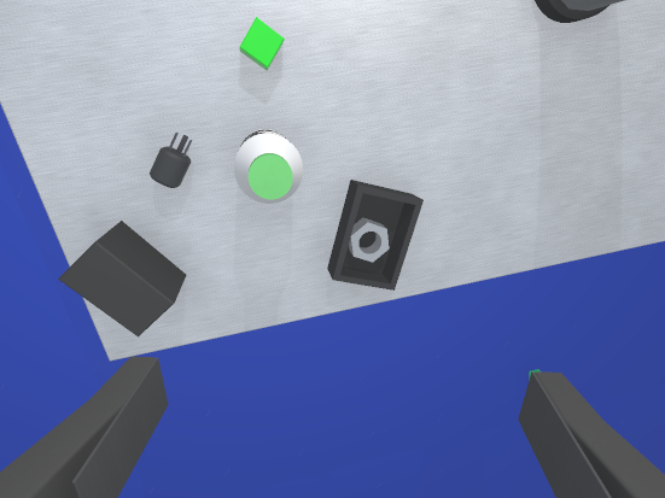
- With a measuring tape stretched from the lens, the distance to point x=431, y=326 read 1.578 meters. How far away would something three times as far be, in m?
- 4.734 meters
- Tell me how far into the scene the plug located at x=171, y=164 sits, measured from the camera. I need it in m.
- about 0.345 meters
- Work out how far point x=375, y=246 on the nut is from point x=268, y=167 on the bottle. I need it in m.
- about 0.188 meters
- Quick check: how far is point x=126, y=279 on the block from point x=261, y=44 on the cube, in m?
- about 0.226 meters
